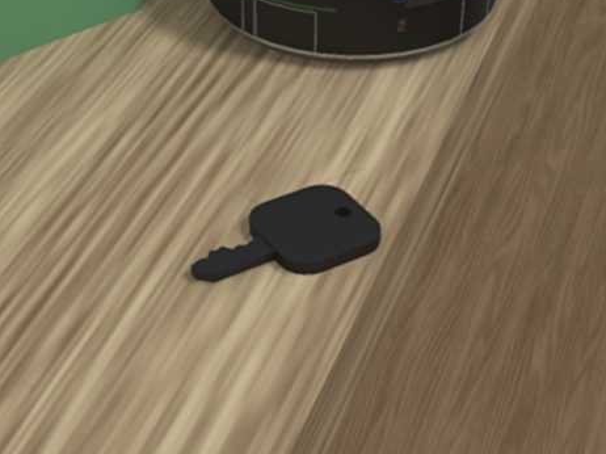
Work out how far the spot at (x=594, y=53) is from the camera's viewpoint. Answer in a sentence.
It's 218.5cm away.

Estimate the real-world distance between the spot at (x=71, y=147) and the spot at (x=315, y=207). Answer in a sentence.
It comes to 6.8cm.

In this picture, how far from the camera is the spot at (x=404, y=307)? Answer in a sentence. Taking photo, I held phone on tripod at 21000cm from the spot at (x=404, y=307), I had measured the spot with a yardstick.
I think there's been a mix-up: it looks like 170.5cm, not 21000cm.

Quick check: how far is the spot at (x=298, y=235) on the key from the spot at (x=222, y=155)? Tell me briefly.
Straight line: 4.2cm.

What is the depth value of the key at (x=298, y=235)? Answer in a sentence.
I'd say 33cm.

